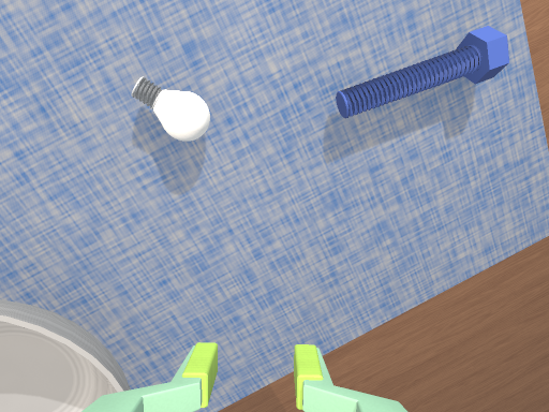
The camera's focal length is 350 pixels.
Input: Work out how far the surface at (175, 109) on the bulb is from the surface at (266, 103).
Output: roughly 5.4 cm
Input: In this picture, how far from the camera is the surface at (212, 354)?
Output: roughly 13.1 cm
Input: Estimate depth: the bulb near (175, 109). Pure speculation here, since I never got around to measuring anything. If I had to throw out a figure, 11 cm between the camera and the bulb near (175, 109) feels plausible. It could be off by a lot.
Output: roughly 17.1 cm
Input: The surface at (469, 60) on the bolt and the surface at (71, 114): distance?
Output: roughly 21.6 cm
